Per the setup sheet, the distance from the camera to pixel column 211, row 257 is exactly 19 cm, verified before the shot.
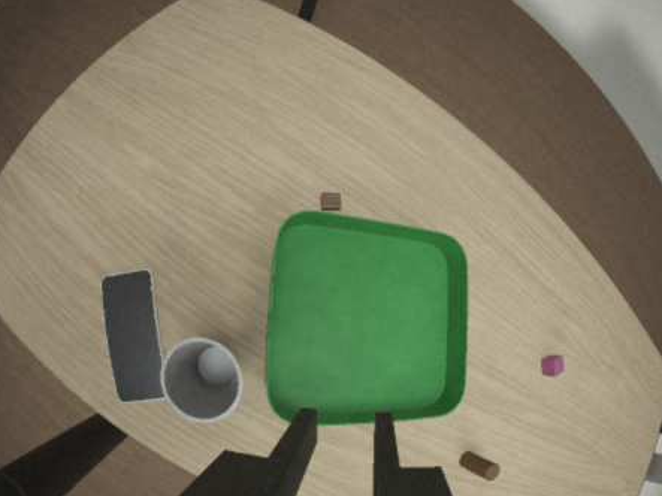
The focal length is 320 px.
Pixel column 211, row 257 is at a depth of 19 cm.
